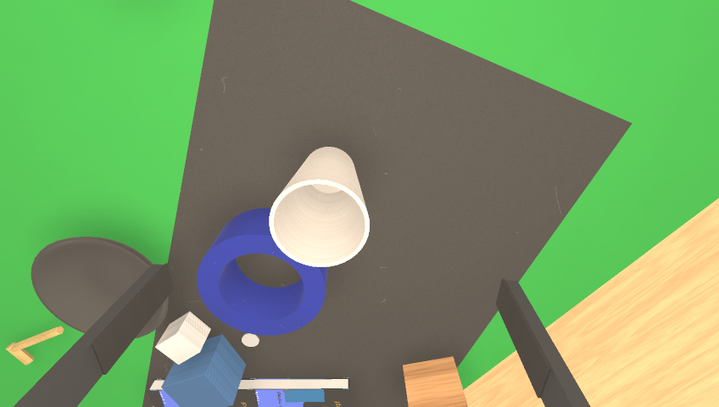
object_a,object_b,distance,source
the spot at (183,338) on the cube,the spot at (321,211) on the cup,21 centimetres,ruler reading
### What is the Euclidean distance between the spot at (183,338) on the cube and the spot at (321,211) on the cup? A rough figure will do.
21 centimetres

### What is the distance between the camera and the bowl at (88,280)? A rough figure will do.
~37 centimetres

